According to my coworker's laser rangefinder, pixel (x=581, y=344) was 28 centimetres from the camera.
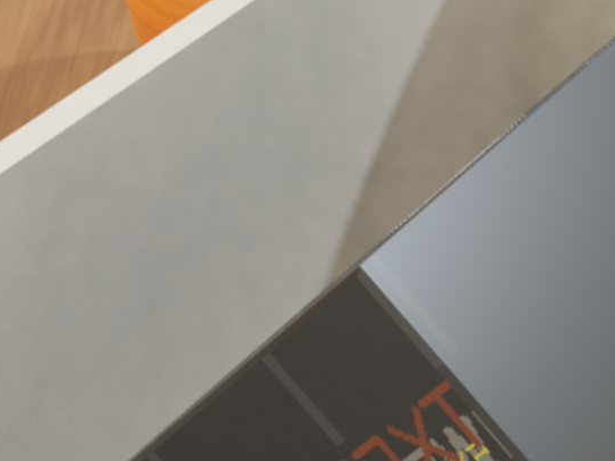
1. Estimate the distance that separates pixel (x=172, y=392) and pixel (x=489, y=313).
Straight line: 13.6 centimetres.
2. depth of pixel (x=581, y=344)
That's given as 28 centimetres.
